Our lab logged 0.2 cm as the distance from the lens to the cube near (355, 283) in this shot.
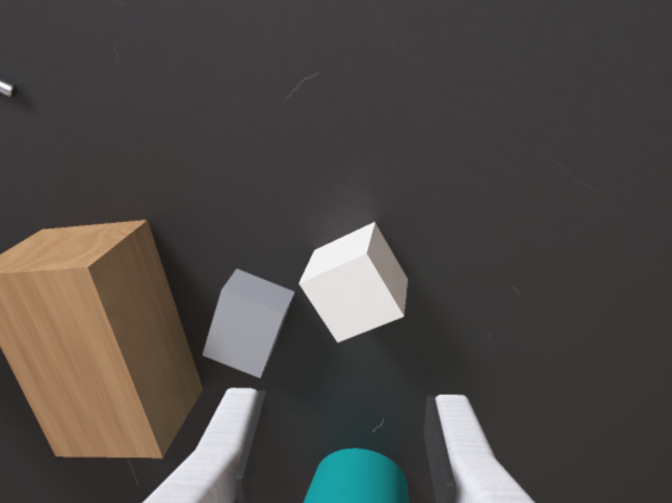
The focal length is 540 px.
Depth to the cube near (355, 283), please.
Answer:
I think there's been a mix-up: it looks like 0.204 metres, not 0.2 cm.
